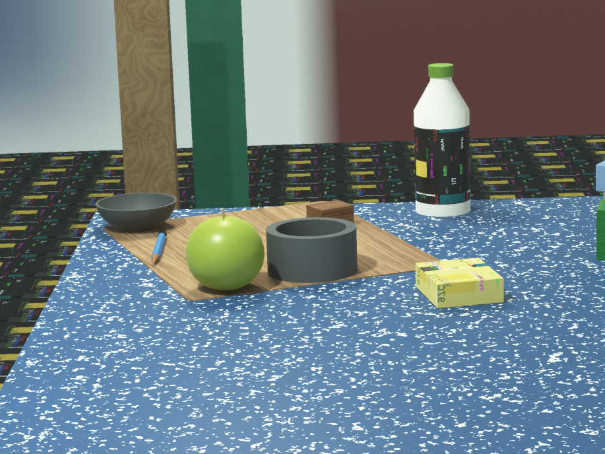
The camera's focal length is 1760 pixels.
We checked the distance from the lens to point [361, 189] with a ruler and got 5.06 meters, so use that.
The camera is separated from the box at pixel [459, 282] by 1.53 meters.
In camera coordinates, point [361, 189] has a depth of 5.06 meters.
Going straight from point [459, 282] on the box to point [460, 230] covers 0.28 meters.
